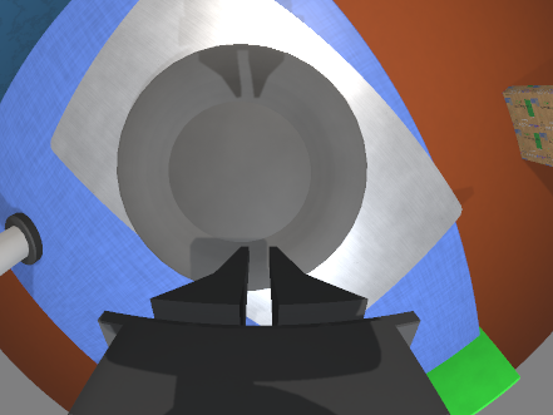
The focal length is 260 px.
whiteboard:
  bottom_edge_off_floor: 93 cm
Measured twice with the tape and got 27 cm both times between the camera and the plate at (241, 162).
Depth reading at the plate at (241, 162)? 27 cm
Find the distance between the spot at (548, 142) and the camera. About 87.8 cm
